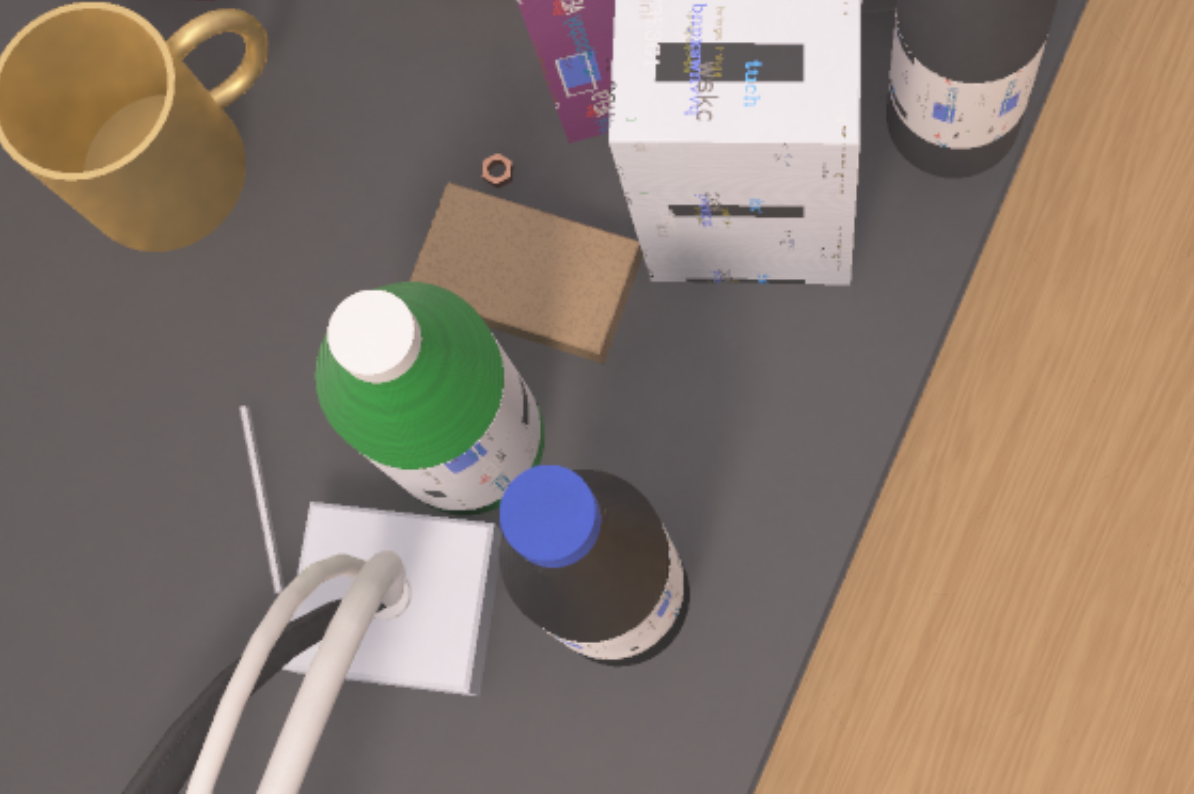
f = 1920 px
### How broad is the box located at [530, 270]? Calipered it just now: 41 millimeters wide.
41 millimeters

